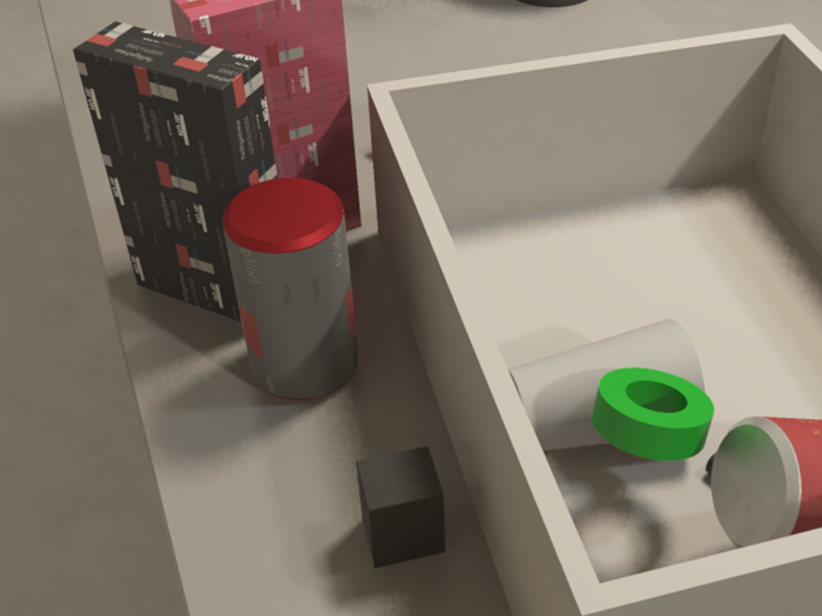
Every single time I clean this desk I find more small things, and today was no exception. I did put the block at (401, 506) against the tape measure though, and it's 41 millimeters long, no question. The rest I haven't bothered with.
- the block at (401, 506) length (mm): 41
